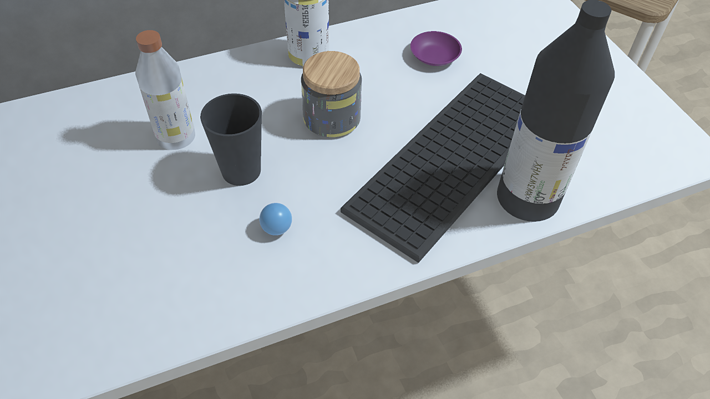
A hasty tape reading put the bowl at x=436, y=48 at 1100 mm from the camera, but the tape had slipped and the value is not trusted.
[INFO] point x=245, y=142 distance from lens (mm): 843
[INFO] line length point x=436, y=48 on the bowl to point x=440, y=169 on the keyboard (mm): 285
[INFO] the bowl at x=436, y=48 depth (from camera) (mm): 1110
